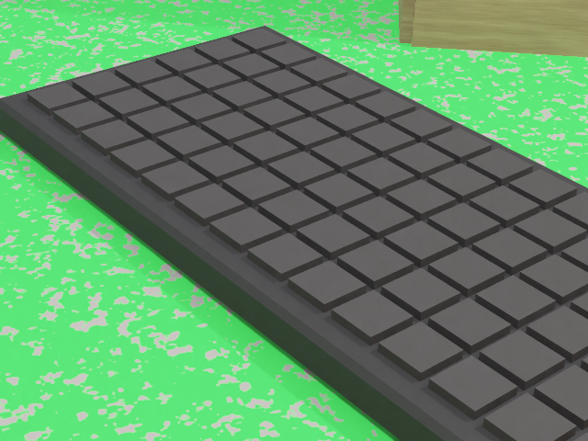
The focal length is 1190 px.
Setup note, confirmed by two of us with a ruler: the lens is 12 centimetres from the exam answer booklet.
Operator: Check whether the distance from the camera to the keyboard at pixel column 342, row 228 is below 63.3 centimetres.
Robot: yes
